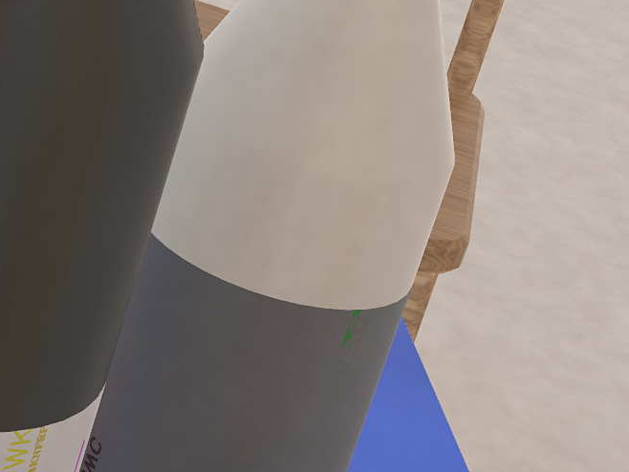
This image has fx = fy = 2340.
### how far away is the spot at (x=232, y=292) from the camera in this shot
The spot at (x=232, y=292) sits about 58.8 cm away.

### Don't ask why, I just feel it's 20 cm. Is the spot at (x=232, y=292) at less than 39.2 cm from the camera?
no

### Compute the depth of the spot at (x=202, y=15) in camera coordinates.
Looks like 215 cm.

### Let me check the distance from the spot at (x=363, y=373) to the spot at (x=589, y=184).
Straight line: 291.8 cm.

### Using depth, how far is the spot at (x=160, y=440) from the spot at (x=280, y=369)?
About 3.8 cm apart.

